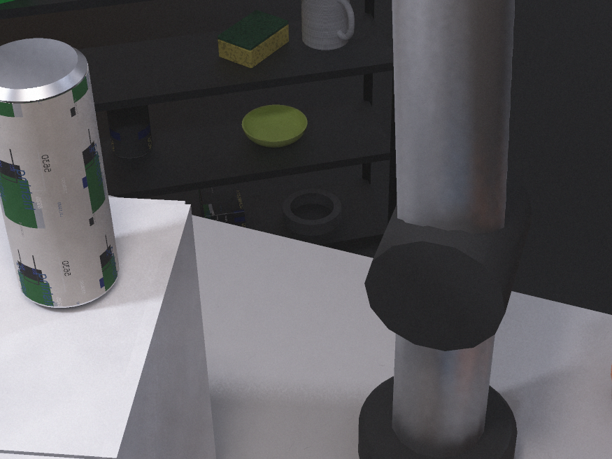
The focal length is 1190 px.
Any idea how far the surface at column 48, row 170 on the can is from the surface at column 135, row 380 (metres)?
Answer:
0.109
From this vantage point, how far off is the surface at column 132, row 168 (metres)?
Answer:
1.914
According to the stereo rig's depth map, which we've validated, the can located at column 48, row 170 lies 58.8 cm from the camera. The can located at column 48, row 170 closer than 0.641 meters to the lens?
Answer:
Yep
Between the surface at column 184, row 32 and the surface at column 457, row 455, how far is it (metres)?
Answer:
2.008
